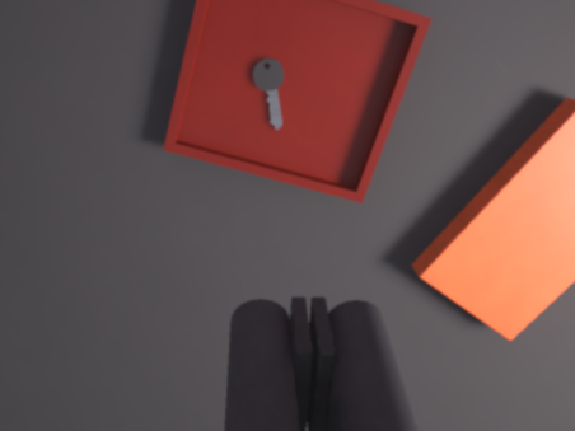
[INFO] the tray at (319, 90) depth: 38.2 cm
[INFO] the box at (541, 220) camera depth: 40.6 cm
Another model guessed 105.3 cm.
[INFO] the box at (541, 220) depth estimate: 40.6 cm
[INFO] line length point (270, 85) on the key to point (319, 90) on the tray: 3.3 cm
